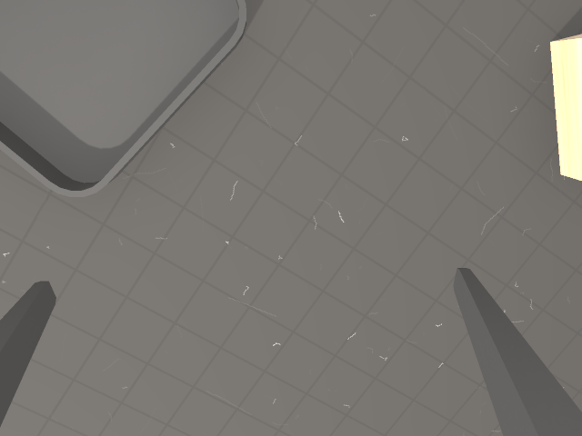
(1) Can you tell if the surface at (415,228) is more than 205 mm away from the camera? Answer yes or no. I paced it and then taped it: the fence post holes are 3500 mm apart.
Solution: yes
